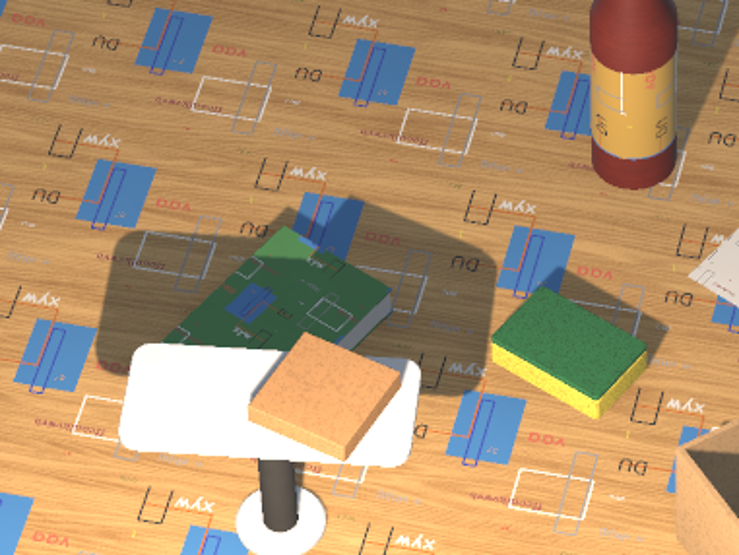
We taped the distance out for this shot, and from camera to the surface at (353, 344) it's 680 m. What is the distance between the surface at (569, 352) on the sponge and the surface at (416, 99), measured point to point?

Approximately 0.35 m.

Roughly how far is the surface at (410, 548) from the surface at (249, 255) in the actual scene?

I'd say 0.36 m.

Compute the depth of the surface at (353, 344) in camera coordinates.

It looks closer to 4.32 m, so I'd double-check that 680 m.

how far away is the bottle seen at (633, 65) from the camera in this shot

The depth is 4.31 m.

